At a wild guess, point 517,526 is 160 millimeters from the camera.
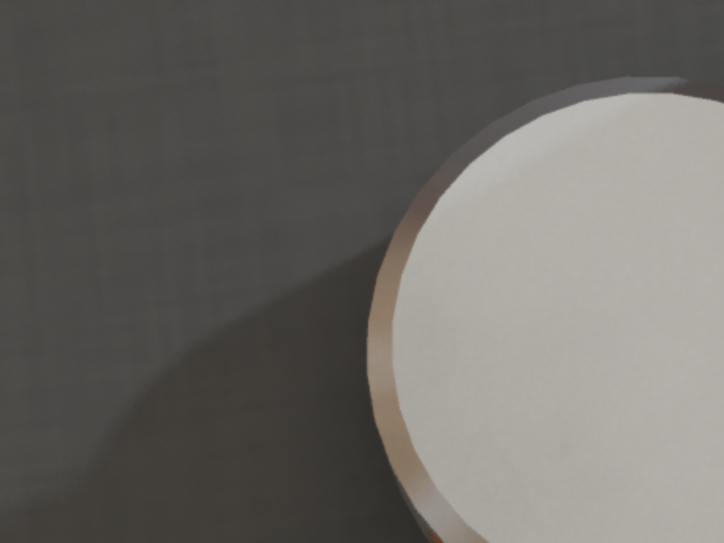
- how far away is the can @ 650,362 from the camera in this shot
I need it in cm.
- About 41.9 cm.
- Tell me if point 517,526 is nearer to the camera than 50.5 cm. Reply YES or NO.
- YES.
